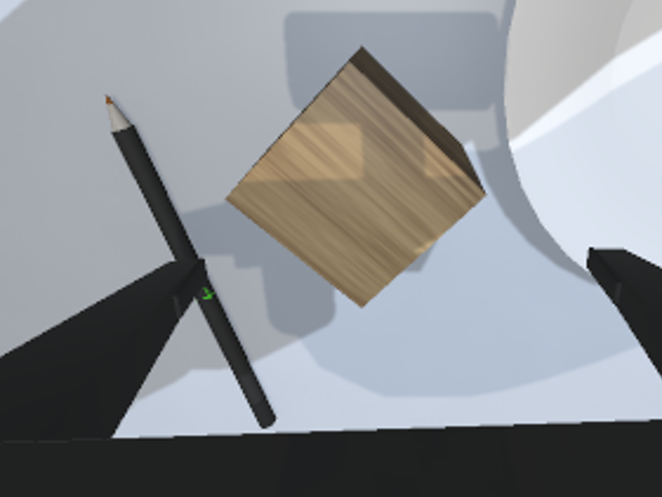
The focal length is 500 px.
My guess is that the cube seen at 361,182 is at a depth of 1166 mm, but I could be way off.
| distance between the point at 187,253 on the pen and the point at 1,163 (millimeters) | 69 |
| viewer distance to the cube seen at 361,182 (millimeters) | 126 |
